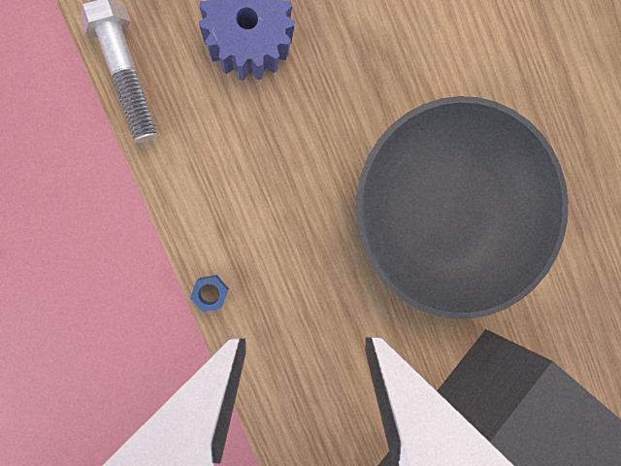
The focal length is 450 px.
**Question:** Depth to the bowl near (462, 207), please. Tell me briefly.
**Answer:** The z-distance from the camera to the bowl near (462, 207) is 23.8 cm.

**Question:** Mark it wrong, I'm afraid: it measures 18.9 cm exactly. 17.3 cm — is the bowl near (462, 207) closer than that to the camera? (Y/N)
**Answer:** N

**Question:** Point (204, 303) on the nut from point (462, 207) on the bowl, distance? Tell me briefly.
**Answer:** Between point (204, 303) on the nut and point (462, 207) on the bowl, the distance is 11.2 cm.

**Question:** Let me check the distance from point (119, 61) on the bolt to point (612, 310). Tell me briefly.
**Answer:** Measured point to point, point (119, 61) on the bolt and point (612, 310) are 22.9 cm apart.

